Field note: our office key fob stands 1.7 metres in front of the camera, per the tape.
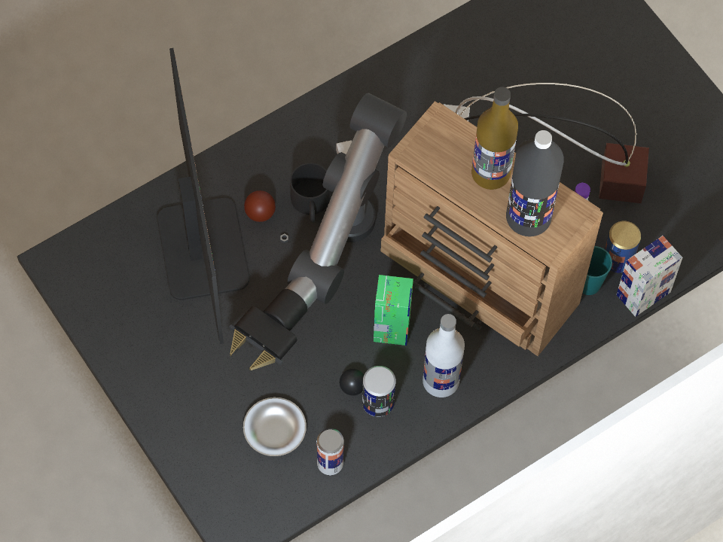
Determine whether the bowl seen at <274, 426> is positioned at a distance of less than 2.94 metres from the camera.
No
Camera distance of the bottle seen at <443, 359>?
4.2 metres
